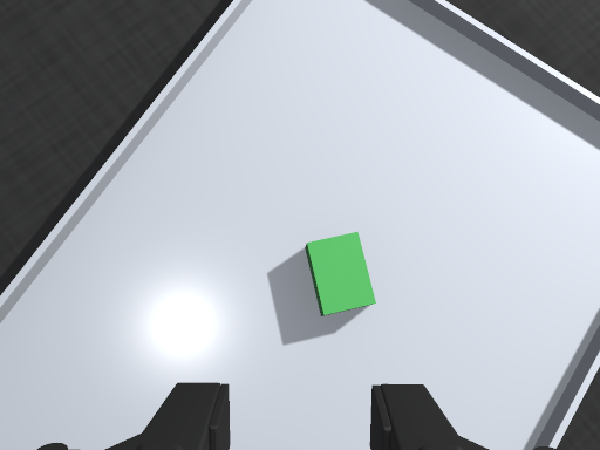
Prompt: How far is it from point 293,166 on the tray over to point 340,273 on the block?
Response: 4.4 centimeters.

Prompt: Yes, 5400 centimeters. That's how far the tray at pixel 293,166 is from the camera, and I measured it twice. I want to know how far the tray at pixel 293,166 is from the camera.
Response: It looks closer to 21.1 centimeters, so I'd double-check that 5400 centimeters.

